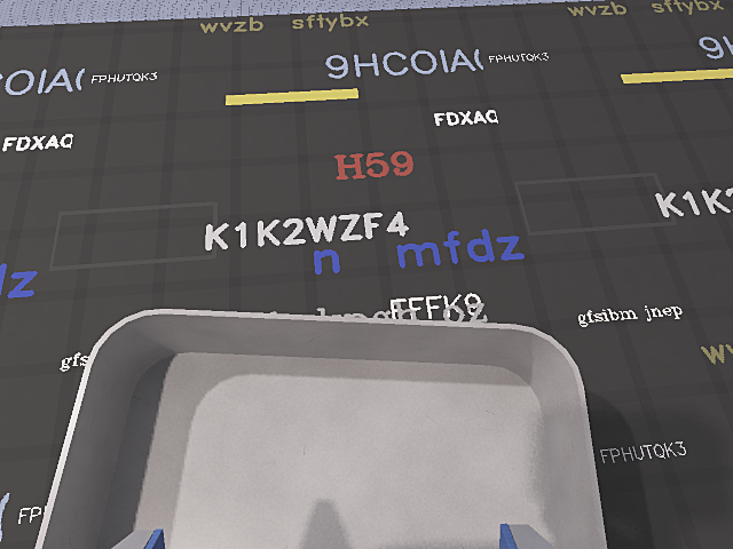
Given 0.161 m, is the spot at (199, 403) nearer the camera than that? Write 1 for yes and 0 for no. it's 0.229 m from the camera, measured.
0
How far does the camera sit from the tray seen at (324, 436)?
0.224 m
